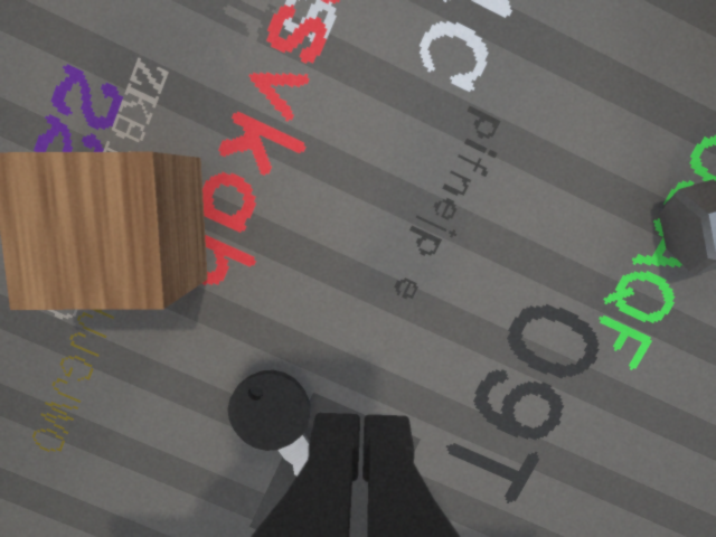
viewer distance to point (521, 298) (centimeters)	13.7
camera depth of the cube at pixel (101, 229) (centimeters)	10.3
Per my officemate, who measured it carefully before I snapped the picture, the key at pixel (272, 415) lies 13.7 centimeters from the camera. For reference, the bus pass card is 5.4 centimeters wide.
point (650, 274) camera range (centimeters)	13.3
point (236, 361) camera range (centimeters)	13.7
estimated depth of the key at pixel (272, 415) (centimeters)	13.7
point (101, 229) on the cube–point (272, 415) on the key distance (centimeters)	6.5
